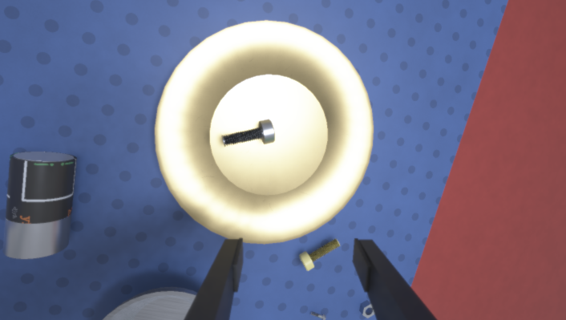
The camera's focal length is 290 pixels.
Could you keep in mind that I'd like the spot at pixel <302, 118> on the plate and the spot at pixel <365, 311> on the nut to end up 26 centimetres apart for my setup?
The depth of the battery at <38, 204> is 17.3 centimetres.
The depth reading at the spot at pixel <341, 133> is 24.2 centimetres.
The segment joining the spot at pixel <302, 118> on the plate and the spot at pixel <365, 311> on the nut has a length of 19.8 centimetres.
